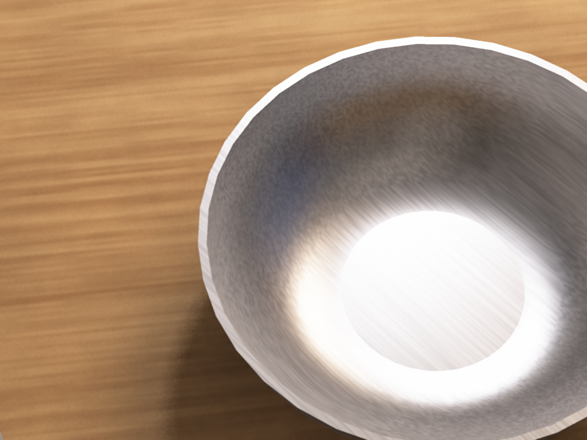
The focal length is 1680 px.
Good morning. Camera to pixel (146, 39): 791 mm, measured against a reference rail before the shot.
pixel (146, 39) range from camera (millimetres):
791
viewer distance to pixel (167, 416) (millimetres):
688
